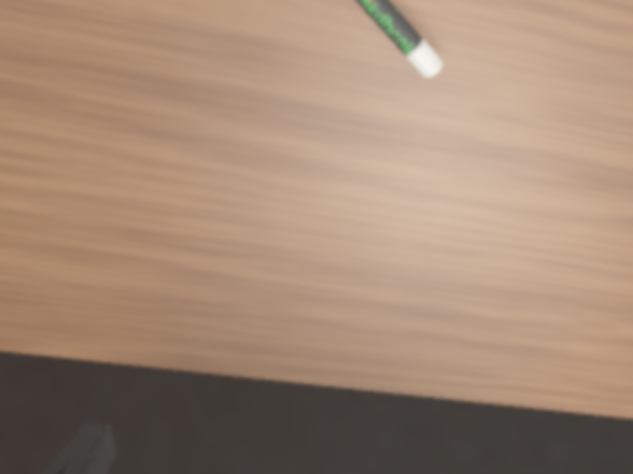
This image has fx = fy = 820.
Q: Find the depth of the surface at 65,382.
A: 77.7 centimetres
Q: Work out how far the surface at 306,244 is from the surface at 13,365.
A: 56.4 centimetres
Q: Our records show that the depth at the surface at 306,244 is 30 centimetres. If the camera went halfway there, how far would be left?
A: 15 centimetres
